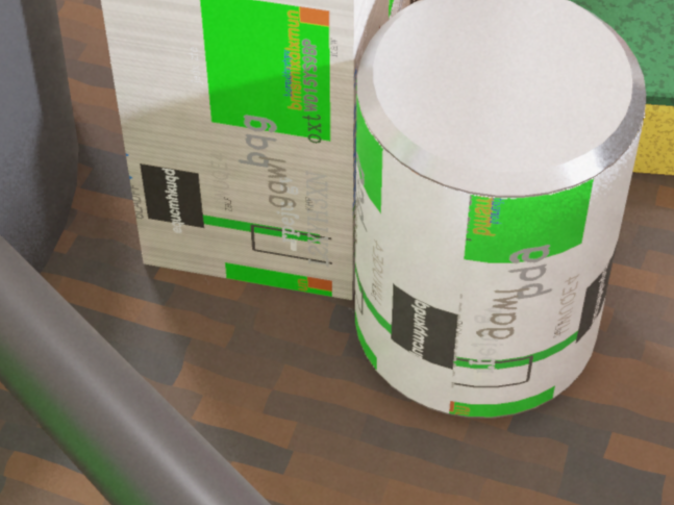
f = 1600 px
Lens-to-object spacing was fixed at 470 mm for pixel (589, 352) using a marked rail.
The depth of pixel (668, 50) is 505 mm.
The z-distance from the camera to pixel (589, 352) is 470 mm.
